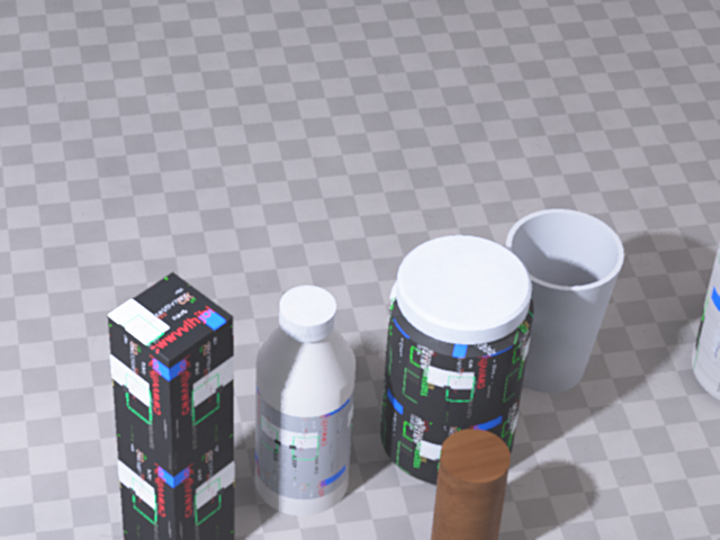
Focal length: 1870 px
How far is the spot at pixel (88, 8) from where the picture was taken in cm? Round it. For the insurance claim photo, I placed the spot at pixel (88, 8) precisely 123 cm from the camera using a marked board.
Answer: The spot at pixel (88, 8) has a depth from the camera of 123 cm.
